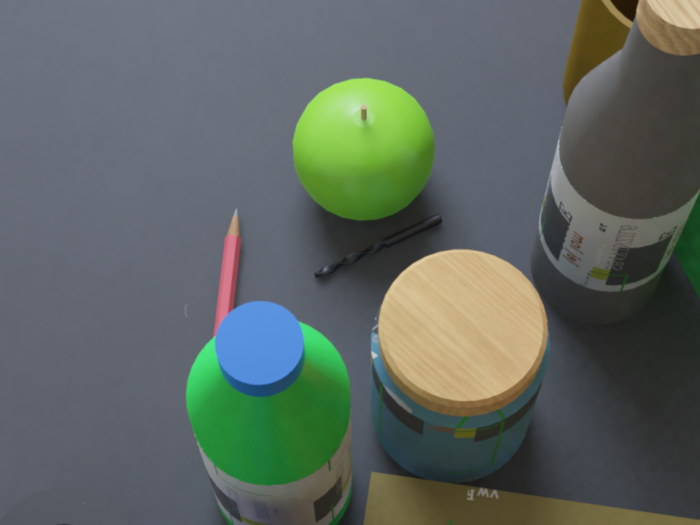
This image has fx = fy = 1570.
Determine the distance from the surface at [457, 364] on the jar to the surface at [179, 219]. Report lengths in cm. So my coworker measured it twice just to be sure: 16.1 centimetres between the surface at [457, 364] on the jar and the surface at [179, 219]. 16.1 centimetres
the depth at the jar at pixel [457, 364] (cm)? approximately 49.2 centimetres
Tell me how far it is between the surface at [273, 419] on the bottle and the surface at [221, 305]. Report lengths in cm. approximately 14.4 centimetres
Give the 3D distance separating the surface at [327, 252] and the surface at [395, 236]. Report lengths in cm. approximately 2.7 centimetres
